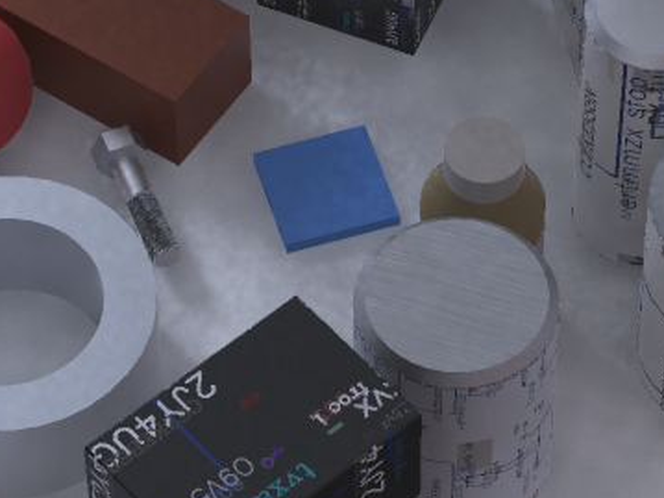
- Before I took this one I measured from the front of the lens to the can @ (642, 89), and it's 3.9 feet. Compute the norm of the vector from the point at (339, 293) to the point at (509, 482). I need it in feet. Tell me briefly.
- 0.3 feet
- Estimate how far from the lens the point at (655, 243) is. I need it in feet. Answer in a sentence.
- It's 3.9 feet away.
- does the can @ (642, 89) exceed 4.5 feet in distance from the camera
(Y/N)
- N.
